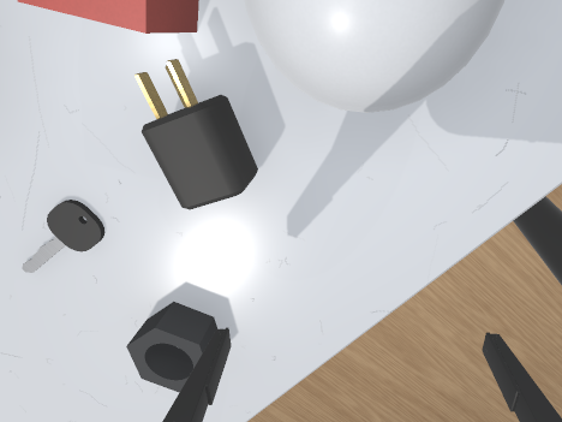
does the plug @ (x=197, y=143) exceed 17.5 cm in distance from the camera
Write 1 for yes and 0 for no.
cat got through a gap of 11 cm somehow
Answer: 0
